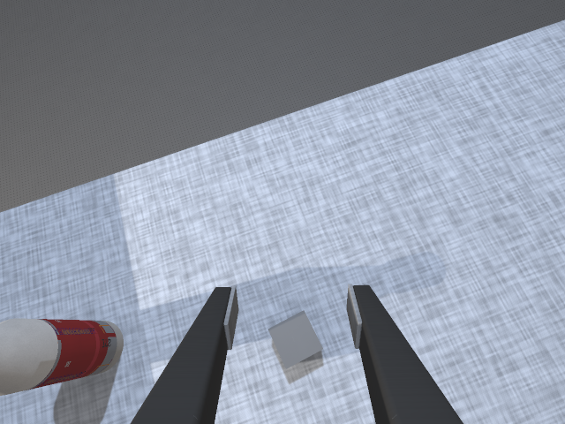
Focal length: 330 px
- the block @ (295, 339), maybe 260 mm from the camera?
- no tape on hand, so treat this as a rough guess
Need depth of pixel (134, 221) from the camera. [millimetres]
Close to 451 mm.

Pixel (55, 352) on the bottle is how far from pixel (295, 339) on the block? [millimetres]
About 220 mm.

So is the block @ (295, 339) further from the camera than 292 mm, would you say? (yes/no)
Yes.

